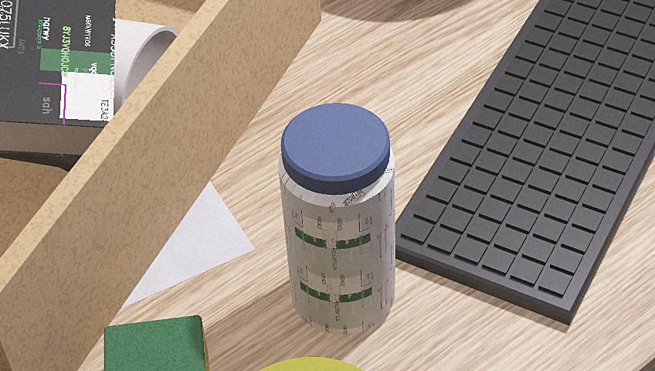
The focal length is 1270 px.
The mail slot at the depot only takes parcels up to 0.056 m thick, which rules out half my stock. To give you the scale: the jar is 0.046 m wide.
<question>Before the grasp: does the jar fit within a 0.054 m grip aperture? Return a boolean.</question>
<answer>True</answer>
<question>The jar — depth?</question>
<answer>~0.507 m</answer>
